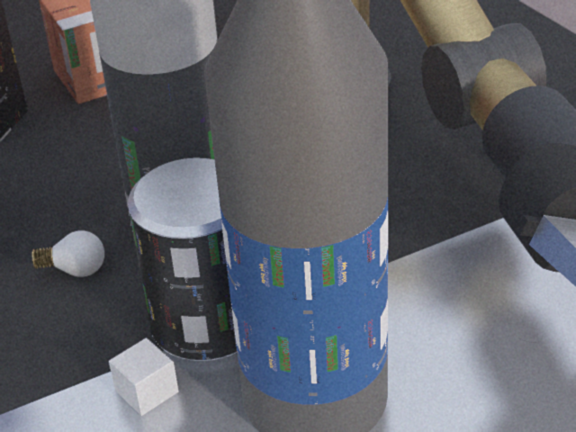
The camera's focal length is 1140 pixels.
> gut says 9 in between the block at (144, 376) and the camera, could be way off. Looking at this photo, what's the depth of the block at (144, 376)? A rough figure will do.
27 in from the camera.
